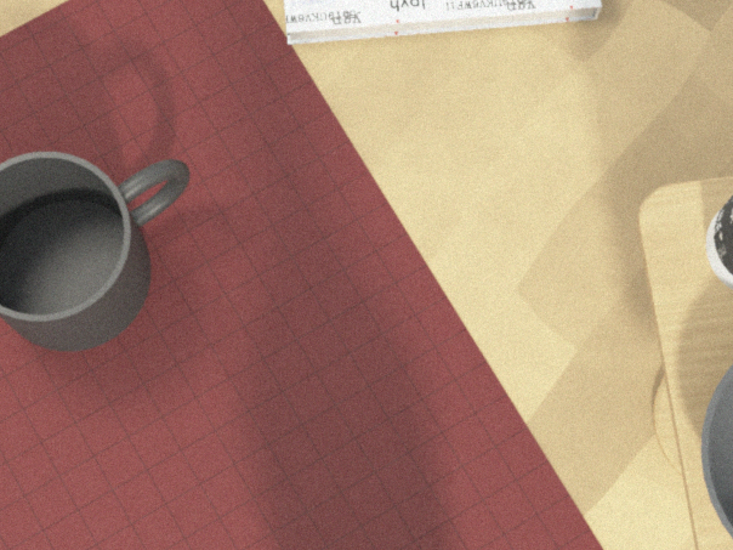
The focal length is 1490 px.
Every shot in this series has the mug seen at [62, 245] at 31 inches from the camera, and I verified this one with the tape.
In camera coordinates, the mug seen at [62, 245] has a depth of 31 inches.
